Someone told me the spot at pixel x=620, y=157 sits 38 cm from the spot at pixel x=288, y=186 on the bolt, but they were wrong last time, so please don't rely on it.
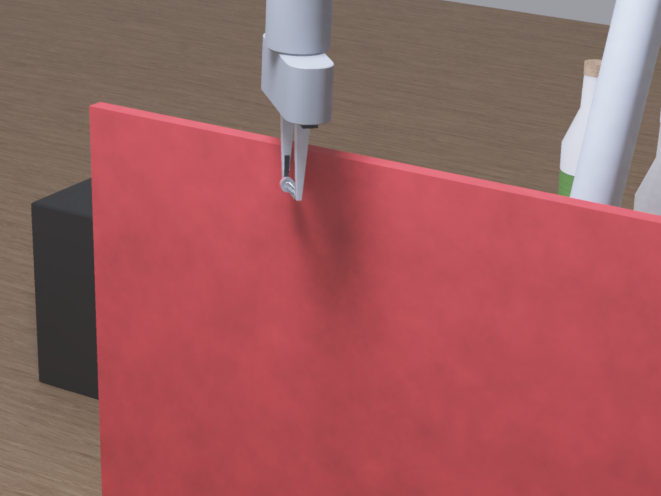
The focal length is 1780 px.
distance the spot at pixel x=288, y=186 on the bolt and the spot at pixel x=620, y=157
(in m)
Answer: about 0.36 meters
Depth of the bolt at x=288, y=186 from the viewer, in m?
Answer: about 1.88 meters
